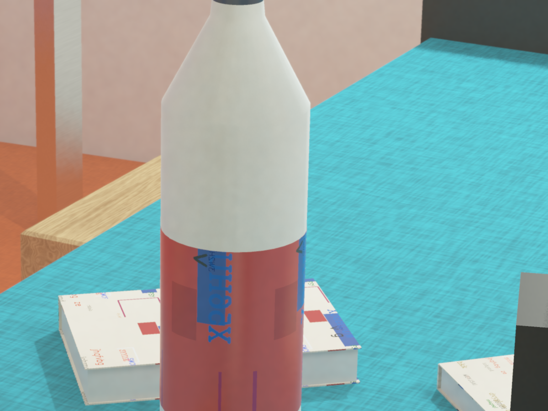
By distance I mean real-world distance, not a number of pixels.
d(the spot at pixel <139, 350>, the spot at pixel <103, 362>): 0.03 metres
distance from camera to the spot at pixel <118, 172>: 3.84 metres
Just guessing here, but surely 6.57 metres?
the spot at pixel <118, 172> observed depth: 3.84 metres
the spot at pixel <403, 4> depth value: 3.61 metres
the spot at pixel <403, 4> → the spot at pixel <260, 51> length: 2.5 metres
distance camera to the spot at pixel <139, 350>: 1.33 metres
